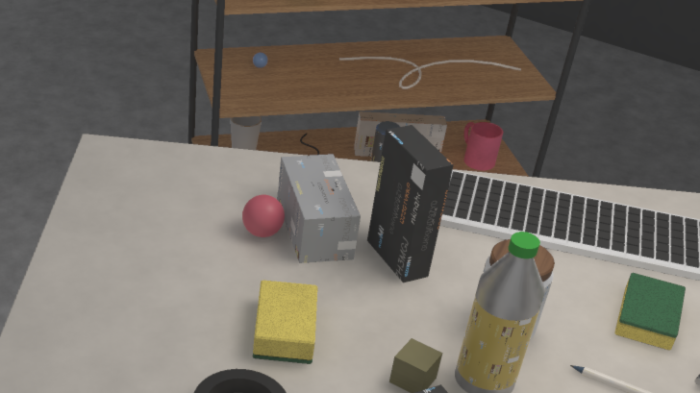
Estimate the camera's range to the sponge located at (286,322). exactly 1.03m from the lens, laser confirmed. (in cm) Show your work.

Depth = 103.0 cm, as given
So the depth is 103.0 cm.
